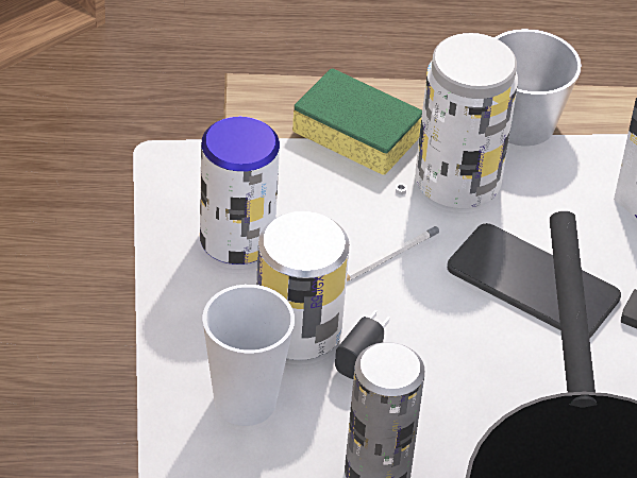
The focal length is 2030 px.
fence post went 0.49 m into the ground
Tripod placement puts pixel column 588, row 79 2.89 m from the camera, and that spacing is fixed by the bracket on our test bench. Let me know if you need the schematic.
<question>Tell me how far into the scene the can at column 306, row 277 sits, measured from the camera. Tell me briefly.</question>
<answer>1.62 m from the camera.</answer>
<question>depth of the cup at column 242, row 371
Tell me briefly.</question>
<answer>That's 1.59 m.</answer>
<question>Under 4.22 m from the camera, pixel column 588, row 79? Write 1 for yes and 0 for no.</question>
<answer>1</answer>
